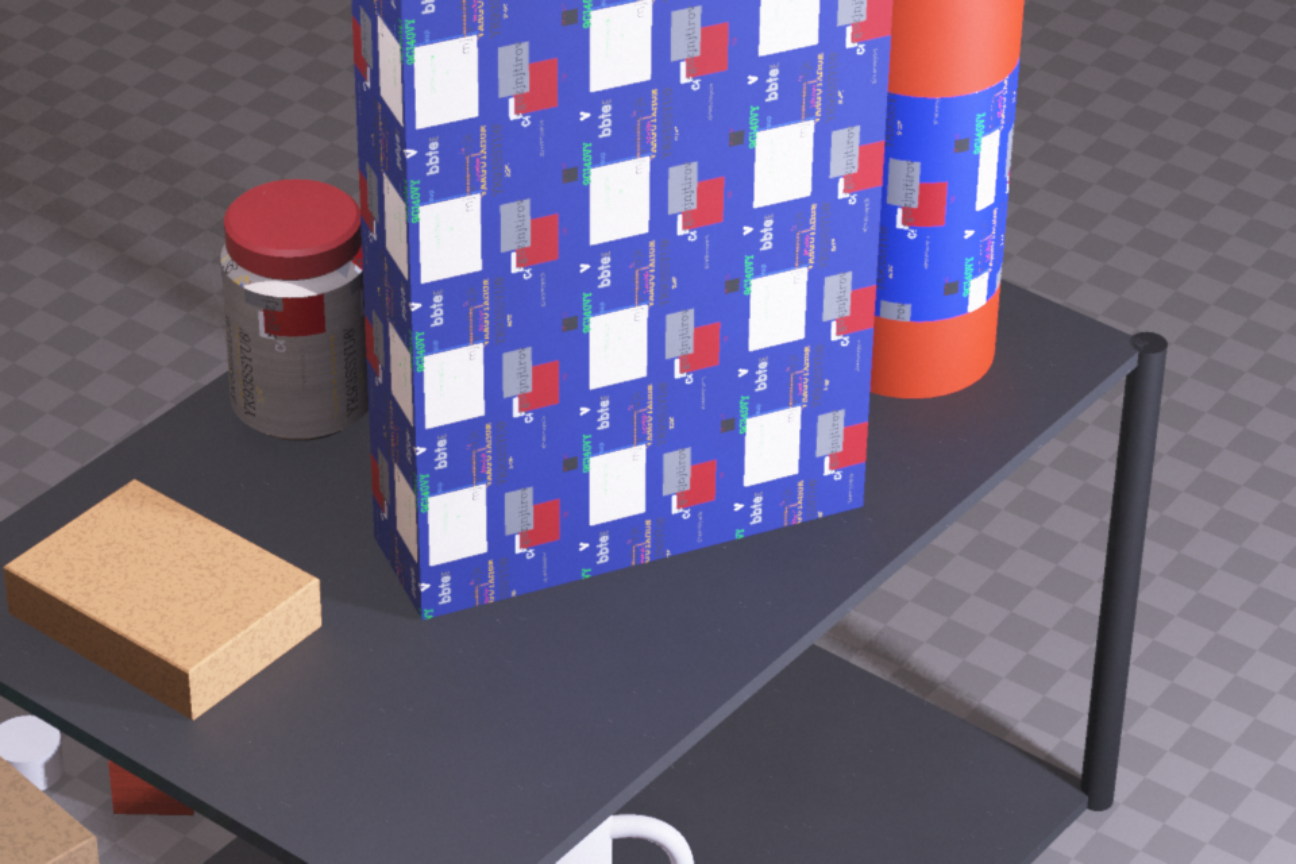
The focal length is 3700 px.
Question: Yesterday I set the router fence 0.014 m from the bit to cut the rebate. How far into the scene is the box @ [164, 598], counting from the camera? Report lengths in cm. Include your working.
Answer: Physical size ≈ 10.3 cm
Opposite edges: (55, 533), (272, 660)
Size in pixels = √((272 − 55)² + (660 − 533)²) = 251 px
Depth = focal length × physical size / size in pixels = 3700 × 10.3 / 251 = 151.8 cm
